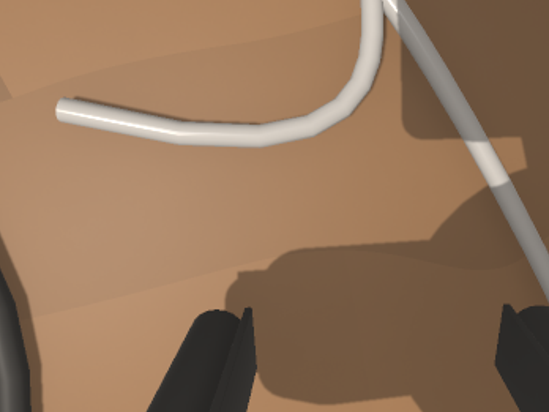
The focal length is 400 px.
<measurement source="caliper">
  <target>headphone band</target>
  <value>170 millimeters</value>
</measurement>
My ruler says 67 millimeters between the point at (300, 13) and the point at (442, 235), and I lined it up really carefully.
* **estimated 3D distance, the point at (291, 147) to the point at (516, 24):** 67 millimeters
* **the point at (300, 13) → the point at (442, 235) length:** 67 millimeters
